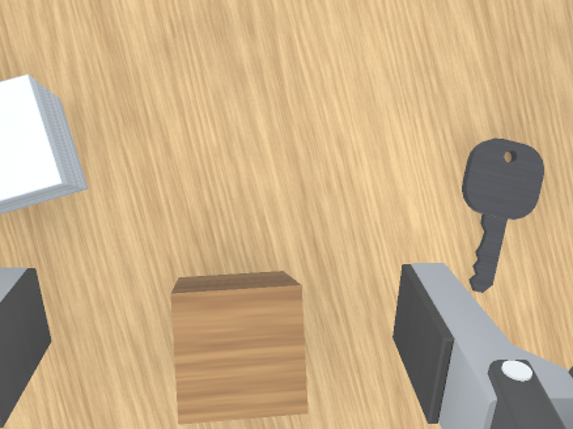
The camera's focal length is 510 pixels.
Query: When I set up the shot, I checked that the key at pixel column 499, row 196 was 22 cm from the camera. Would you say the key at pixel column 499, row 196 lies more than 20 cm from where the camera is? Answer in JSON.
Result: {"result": true}
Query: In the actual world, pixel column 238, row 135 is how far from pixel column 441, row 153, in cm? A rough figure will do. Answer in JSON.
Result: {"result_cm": 9}
